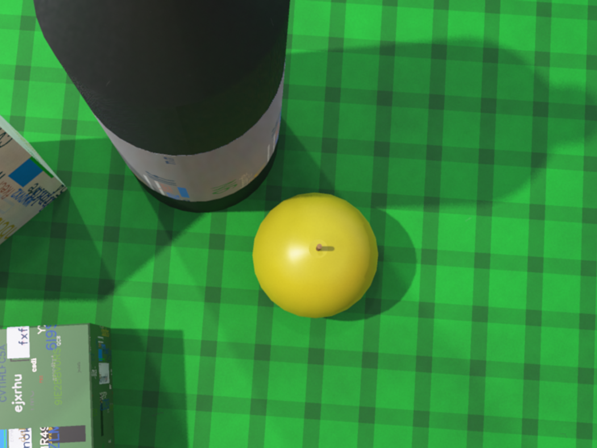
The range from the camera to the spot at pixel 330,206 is 51.1 cm.
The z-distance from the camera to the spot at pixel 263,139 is 45.6 cm.
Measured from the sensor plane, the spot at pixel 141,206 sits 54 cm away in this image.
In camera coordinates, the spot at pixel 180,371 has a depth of 52.8 cm.
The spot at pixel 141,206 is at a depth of 54 cm.
